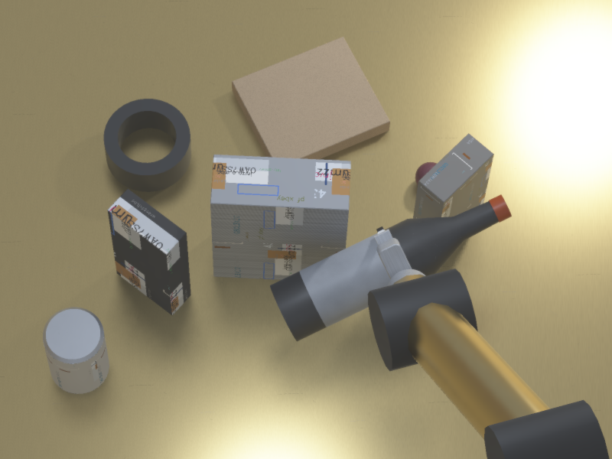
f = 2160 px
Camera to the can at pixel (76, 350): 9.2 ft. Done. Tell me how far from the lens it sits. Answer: 9.2 ft
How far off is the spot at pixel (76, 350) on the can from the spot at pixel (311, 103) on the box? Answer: 1.7 ft
